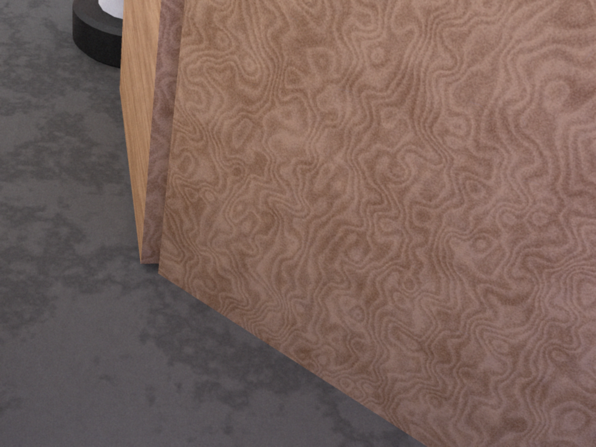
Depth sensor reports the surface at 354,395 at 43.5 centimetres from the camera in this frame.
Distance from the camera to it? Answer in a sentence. That's 43.5 centimetres.
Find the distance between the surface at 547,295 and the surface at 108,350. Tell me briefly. 23.5 centimetres
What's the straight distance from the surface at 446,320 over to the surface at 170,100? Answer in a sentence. I get 18.2 centimetres.
